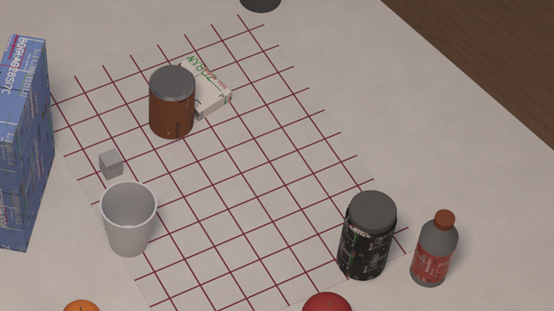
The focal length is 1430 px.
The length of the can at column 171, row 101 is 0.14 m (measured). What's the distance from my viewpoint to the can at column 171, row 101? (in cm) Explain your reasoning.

True size = 14.0 cm (given)
Edge pixels: (171, 139), (172, 65)
Size in the image = √((172 − 171)² + (139 − 65)²) = 74 px
Distance from the camera = focal length × true size ÷ size in the image = 1430 × 14.0 ÷ 74 = 270.5 cm
